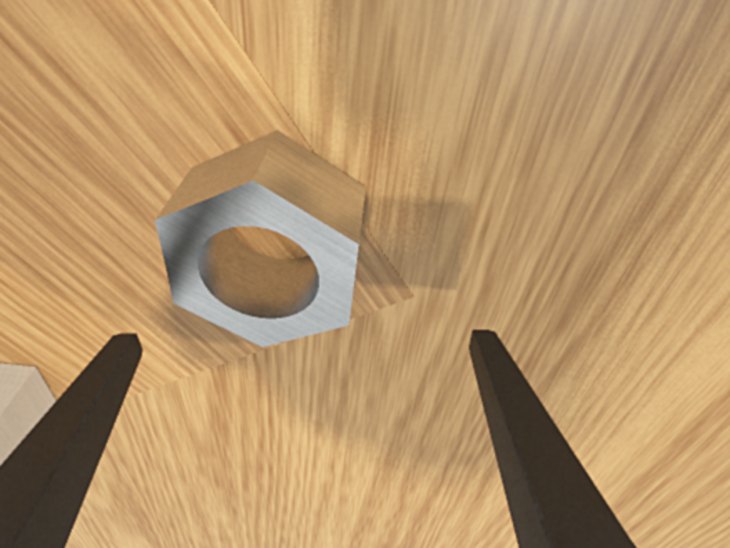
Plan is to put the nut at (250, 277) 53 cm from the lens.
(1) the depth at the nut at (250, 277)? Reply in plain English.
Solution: Seen from the camera, the nut at (250, 277) lies at a depth of 11.1 cm.
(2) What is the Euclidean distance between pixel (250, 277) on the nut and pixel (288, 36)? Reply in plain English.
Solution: In the real scene, pixel (250, 277) on the nut and pixel (288, 36) are separated by 5.3 cm, point to point.
